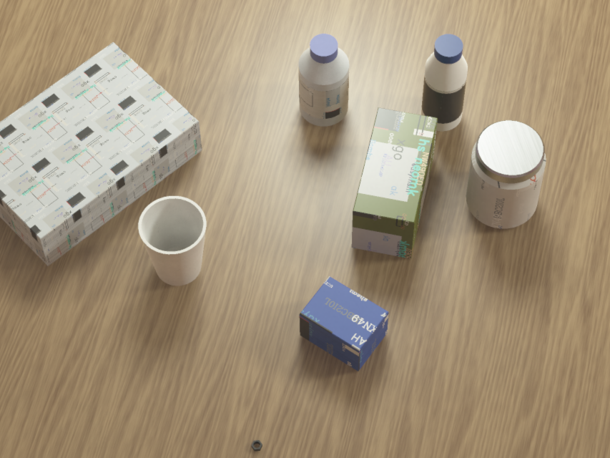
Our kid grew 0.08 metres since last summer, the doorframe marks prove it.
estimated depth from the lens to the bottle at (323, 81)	1.8 metres
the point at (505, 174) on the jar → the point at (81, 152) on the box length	0.45 metres
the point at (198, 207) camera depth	1.71 metres
